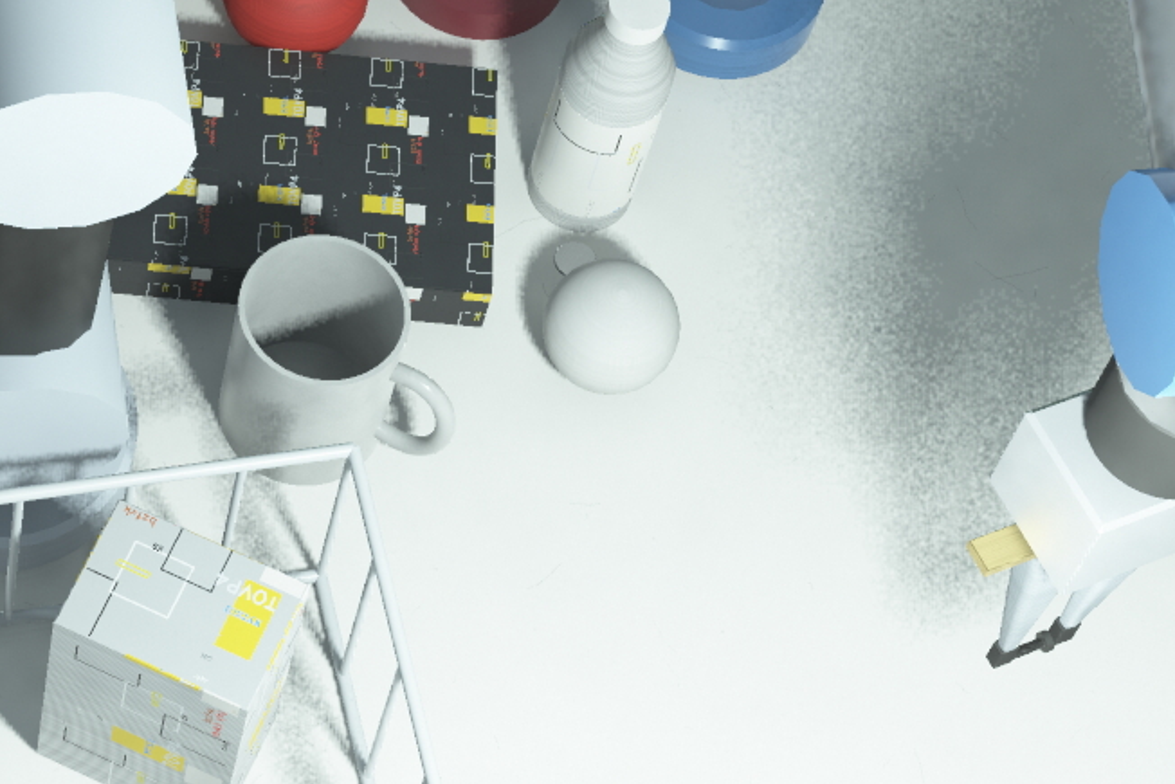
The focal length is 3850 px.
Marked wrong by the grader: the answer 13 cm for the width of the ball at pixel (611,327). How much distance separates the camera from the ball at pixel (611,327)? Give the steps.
Actual span ≈ 6.6 cm
Opposite edges: (543, 326), (678, 326)
Apparent span = 678 - 543 = 135 px
Distance = focal length × actual span / apparent span = 3850 × 6.6 / 135 = 188.2 cm
